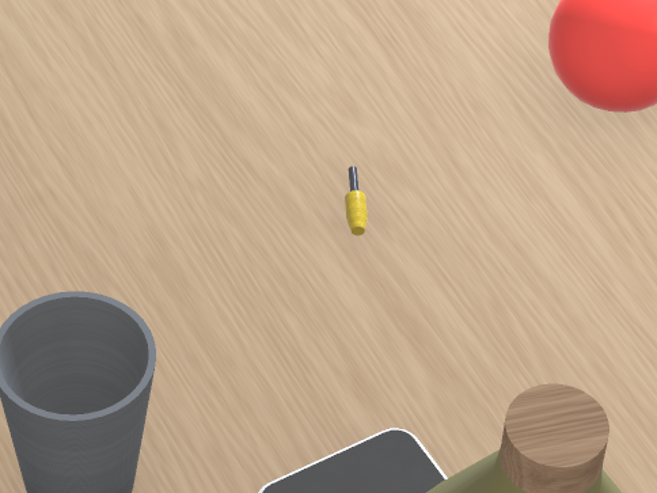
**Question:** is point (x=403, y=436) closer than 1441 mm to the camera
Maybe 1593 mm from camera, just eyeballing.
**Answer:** Yep

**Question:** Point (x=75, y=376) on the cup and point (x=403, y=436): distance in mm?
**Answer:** 142

